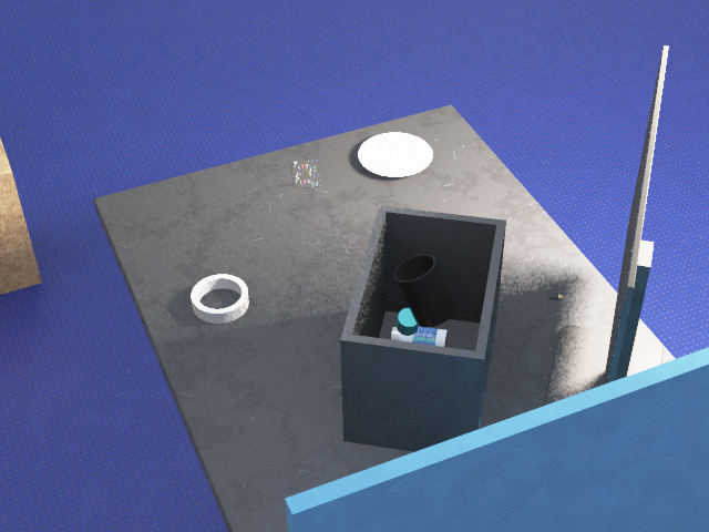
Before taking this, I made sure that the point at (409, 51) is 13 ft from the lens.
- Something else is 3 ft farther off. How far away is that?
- 16 ft.
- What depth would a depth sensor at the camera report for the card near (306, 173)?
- About 7.4 ft.
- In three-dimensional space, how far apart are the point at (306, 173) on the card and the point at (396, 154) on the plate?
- About 0.6 ft.
